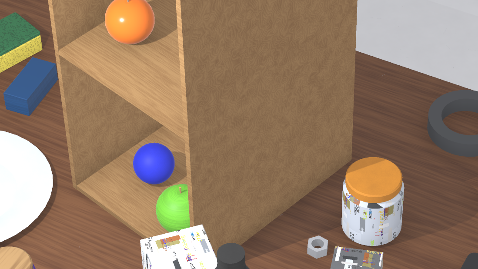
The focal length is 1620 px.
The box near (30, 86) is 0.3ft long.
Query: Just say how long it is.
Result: 0.3ft.
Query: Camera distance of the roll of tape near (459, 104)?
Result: 7.5ft.
